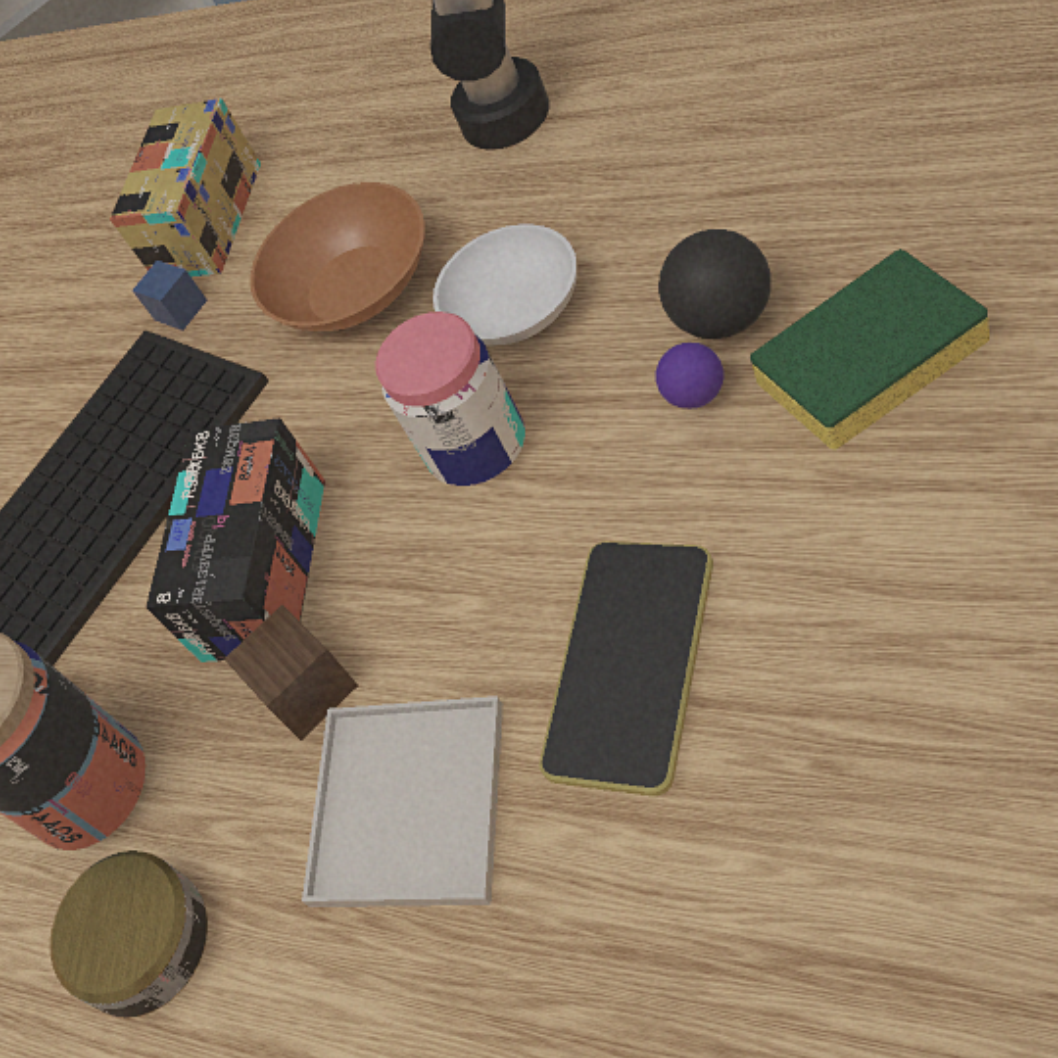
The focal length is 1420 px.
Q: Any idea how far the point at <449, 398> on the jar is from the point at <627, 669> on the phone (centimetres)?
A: 18.6
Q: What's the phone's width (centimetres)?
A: 7.1
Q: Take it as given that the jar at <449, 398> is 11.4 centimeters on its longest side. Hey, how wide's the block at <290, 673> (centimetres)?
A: 6.2
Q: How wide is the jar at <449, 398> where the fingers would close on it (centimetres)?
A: 6.7
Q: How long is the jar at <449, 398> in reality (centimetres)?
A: 11.4
